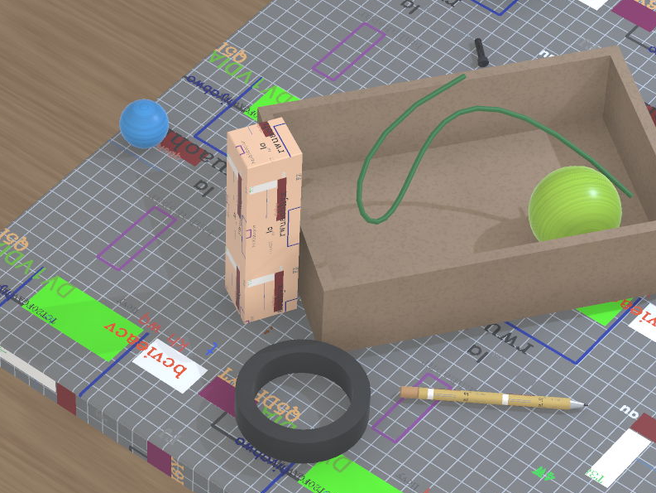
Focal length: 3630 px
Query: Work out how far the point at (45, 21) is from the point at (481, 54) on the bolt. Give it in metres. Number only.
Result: 1.36
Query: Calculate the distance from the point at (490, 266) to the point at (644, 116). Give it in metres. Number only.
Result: 0.2
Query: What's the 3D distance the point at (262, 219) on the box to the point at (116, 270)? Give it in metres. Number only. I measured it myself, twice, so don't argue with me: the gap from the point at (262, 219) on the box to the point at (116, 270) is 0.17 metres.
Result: 0.17
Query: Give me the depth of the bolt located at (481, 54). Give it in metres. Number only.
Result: 3.05
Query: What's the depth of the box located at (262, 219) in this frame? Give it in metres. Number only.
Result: 2.76
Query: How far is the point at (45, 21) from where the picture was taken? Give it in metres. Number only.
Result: 4.34
